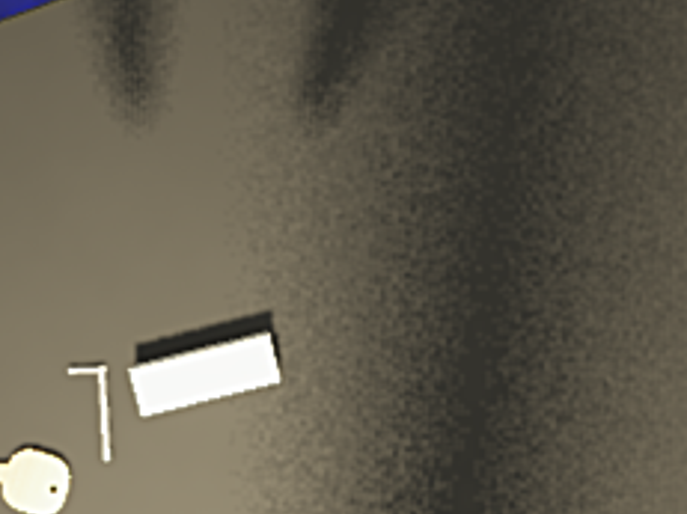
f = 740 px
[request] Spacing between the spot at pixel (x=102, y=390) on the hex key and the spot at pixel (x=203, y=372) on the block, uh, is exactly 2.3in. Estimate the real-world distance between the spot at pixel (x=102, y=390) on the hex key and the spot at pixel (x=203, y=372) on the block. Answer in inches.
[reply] 2.3in.
